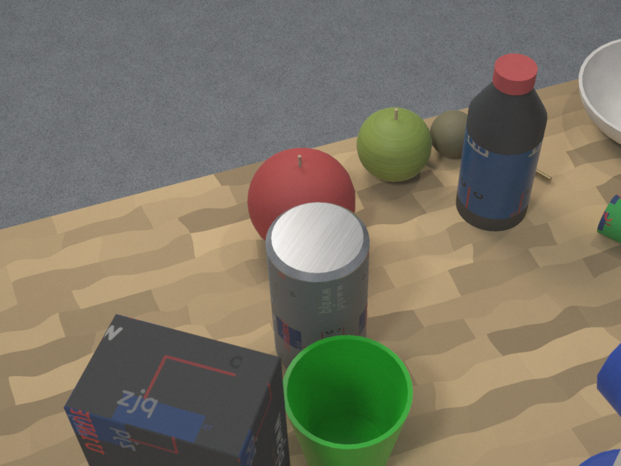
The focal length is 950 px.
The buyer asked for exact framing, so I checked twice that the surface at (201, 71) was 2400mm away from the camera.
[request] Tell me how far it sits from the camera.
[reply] 2400mm.
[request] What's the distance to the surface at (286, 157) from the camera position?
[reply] 722mm.
